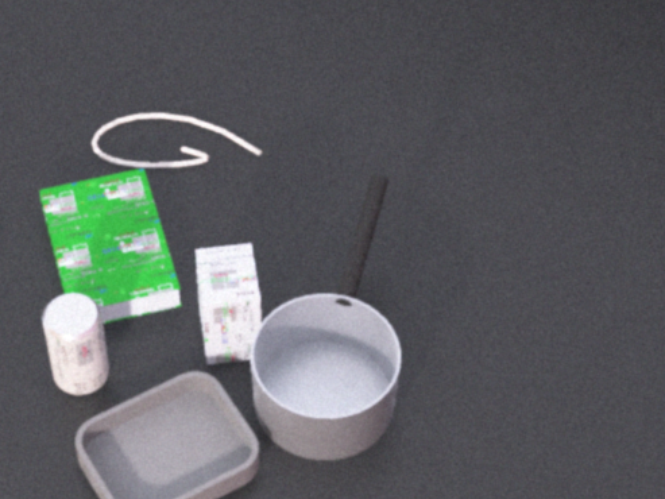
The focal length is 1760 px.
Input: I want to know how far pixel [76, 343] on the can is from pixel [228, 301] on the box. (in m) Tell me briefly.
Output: Around 0.18 m.
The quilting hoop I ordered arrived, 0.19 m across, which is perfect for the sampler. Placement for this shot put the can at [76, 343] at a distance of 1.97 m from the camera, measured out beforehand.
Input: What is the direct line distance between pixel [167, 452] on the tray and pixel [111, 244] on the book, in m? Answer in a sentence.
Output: I get 0.29 m.
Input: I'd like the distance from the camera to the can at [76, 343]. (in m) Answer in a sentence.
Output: No need to estimate: it's 1.97 m.
